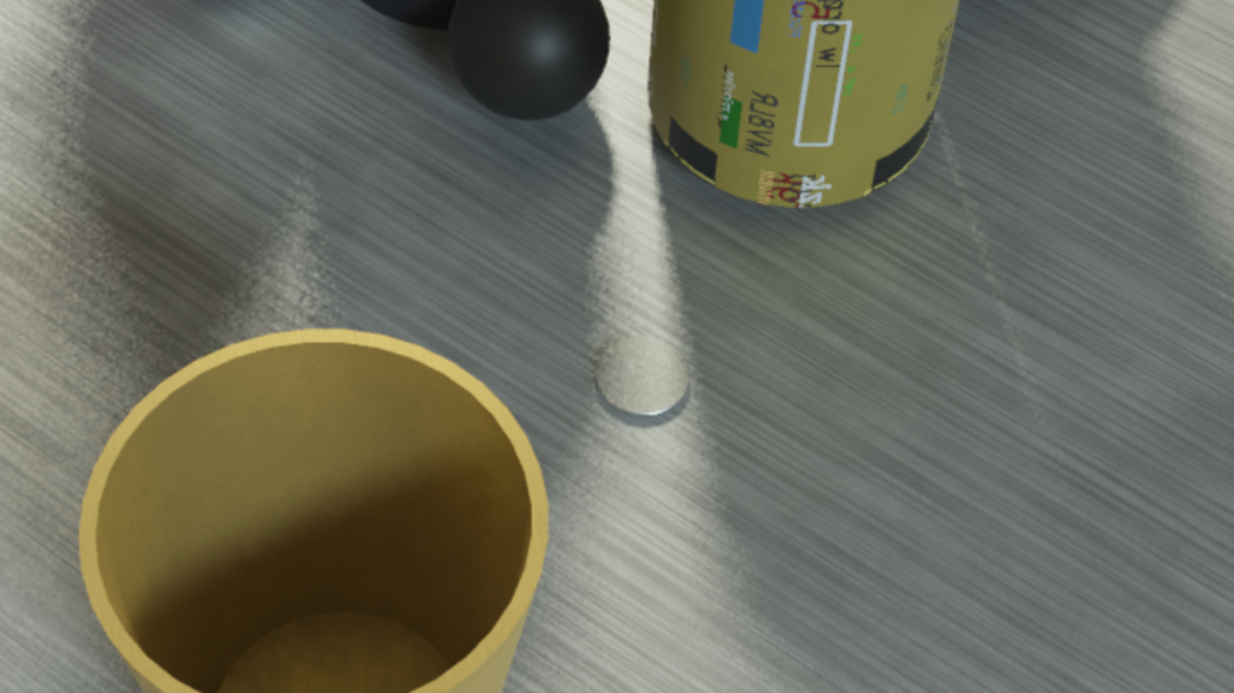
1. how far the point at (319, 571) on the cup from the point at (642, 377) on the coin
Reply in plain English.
About 9.4 cm apart.
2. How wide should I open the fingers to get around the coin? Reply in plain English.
roughly 2.1 cm
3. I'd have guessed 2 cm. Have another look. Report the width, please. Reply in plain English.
Probably around 2.1 cm.
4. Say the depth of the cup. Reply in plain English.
Somewhere near 52.5 cm.
